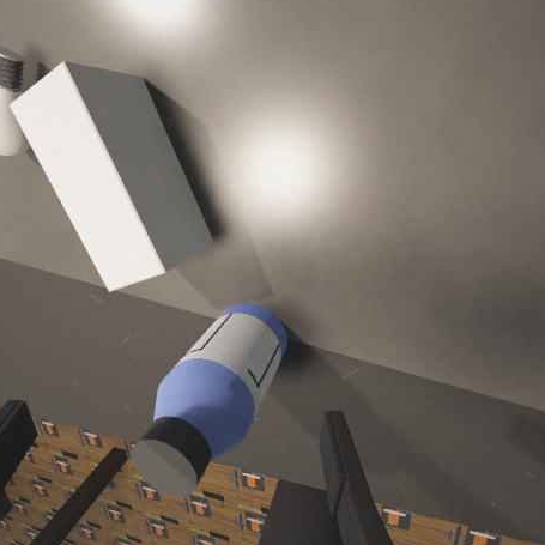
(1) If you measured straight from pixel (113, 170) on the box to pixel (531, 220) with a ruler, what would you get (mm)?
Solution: 187
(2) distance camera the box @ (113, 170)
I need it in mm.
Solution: 157
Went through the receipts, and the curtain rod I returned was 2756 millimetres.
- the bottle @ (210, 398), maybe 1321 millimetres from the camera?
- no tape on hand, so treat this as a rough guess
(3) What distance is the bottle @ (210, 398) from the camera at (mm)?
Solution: 153
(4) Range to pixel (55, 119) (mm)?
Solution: 157
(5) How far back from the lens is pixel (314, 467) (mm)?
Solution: 262
